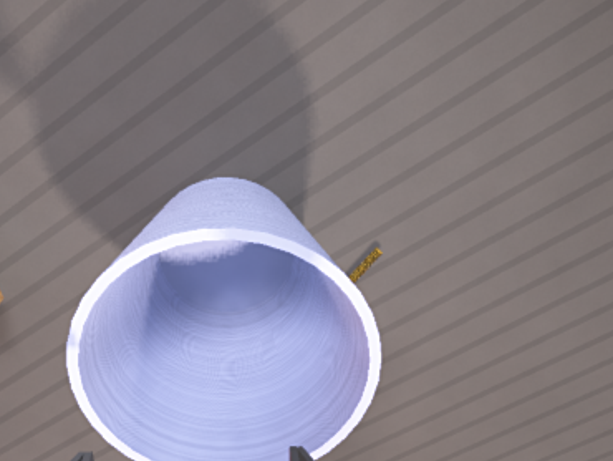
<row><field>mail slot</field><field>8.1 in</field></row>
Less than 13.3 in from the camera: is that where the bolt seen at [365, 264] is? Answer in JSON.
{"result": true}
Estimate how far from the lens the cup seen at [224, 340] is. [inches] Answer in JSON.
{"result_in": 8.4}
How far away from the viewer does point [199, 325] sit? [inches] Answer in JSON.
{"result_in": 8.6}
